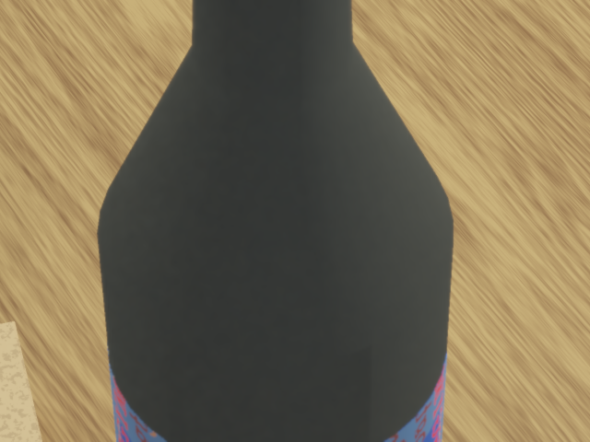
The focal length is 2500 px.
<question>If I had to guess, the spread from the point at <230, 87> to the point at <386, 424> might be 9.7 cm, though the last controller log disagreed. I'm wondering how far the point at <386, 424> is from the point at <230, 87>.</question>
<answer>approximately 9.3 cm</answer>
